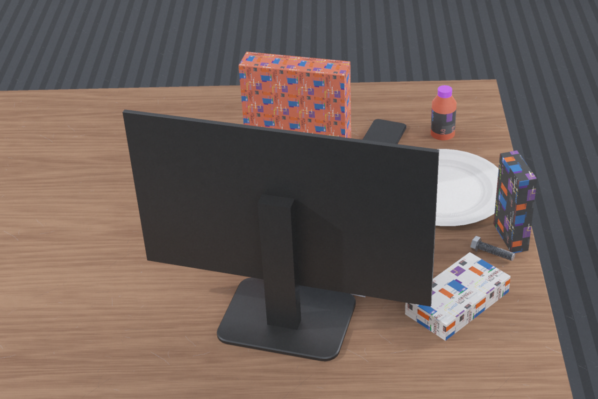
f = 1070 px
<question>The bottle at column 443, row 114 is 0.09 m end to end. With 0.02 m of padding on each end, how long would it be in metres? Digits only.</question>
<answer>0.13</answer>
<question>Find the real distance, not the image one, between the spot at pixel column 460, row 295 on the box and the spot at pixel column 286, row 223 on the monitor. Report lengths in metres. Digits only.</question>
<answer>0.27</answer>
